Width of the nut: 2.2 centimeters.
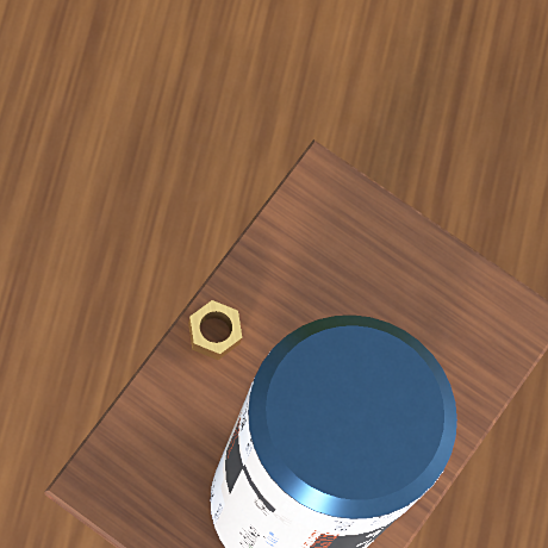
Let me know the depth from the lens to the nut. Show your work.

True span = 2.2 cm (as stated)
Edges: (190, 320), (241, 340)
Apparent span = √((241 - 190)² + (340 - 320)²) = 55 px
Focal length ≈ 1750 px
Distance from the camera = focal length · true span / apparent span = 1750 · 2.2 / 55 = 70.0 cm
